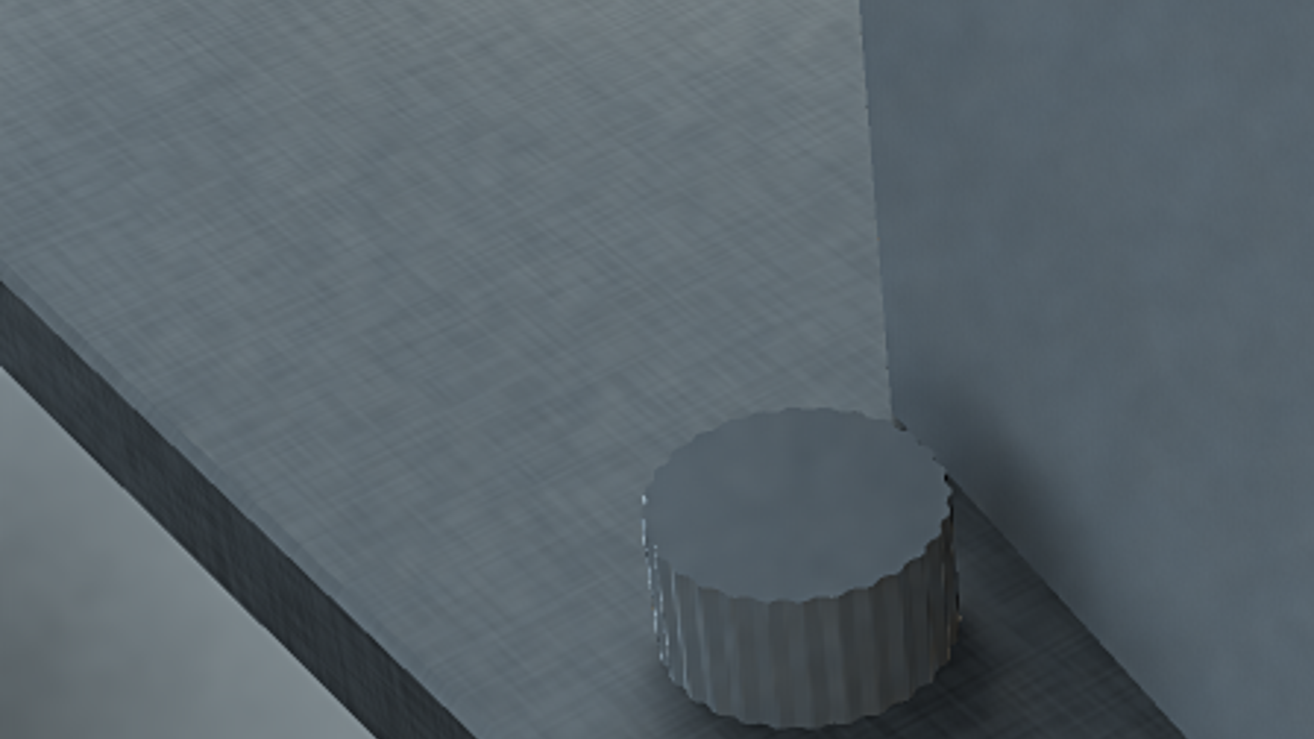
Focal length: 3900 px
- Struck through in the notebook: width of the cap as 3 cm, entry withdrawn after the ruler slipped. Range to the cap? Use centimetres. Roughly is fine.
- 58 cm
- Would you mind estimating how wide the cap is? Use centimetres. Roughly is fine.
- 5 cm
